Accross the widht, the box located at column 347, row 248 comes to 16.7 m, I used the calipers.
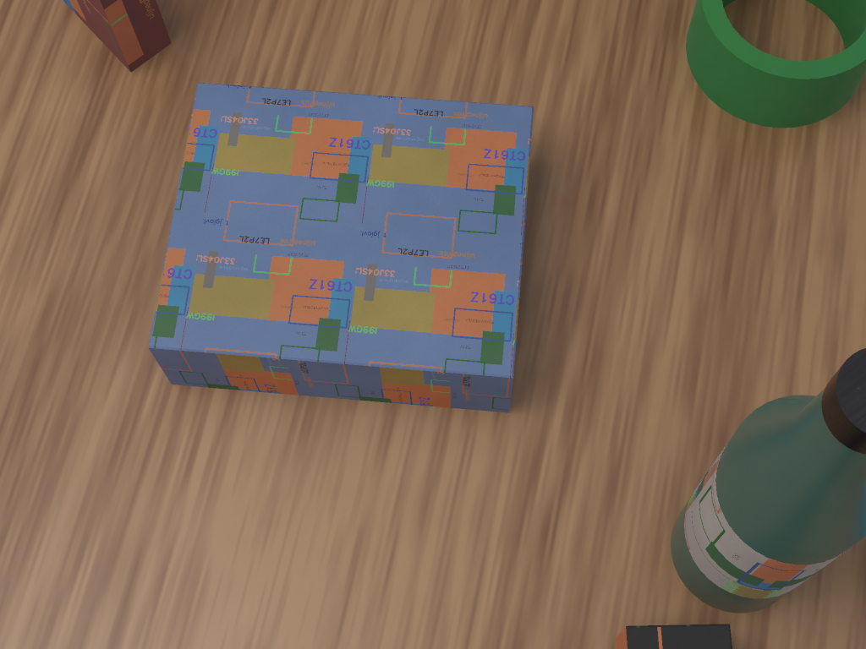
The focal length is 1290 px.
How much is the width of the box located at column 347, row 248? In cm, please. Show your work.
16.7 m can't be right, so I'll go by the picture.
Depth: about 60.9 cm
Endpoints: (170, 230), (522, 259)
Apparent span = sqrt((522 - 170)^2 + (259 - 230)^2) = 353 px
Actual span = depth * apparent span / focal length = 60.9 * 353 / 1290 = 16.7 cm
